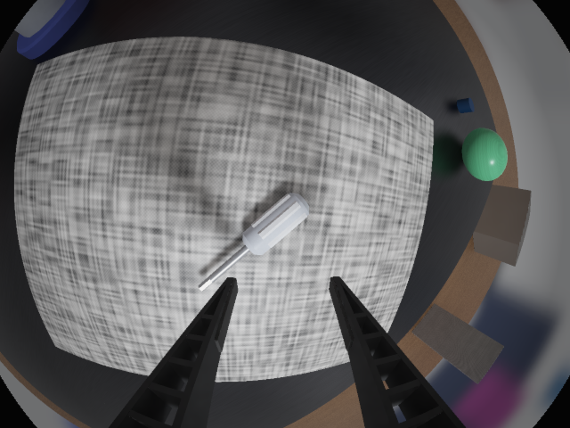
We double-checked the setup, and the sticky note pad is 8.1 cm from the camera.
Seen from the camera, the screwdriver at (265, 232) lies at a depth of 11 cm.
